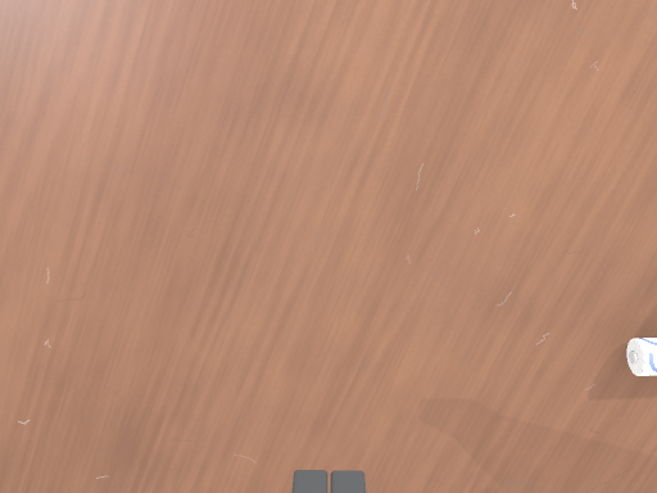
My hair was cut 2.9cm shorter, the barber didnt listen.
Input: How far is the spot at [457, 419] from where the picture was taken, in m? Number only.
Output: 0.255
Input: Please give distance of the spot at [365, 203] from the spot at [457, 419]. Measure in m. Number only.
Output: 0.099
